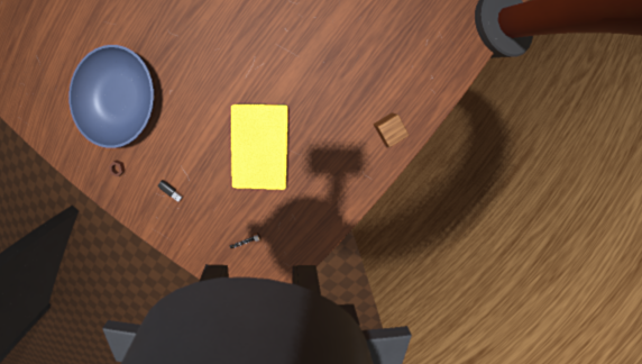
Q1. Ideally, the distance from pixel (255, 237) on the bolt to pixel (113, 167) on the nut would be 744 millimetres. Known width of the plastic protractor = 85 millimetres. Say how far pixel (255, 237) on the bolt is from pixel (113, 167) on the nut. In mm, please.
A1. 218 millimetres

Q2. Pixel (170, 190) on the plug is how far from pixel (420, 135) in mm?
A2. 325 millimetres

